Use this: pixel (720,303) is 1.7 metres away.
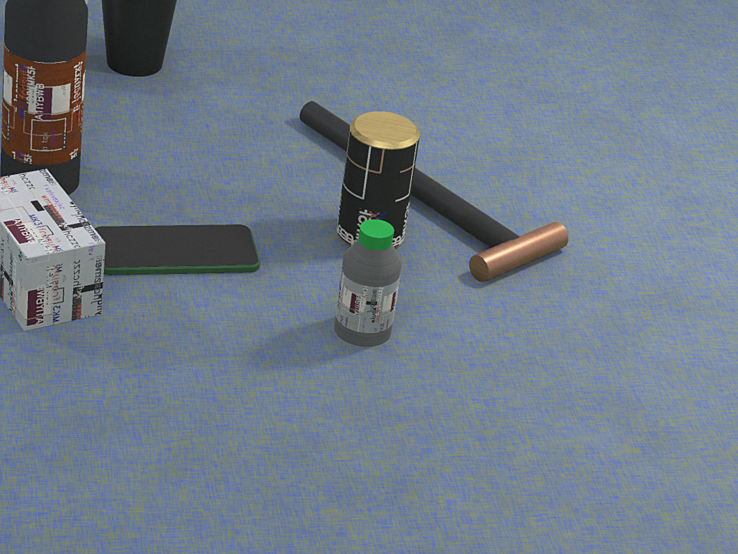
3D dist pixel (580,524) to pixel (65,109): 0.5 metres
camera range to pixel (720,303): 1.7 metres
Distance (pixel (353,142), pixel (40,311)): 0.3 metres
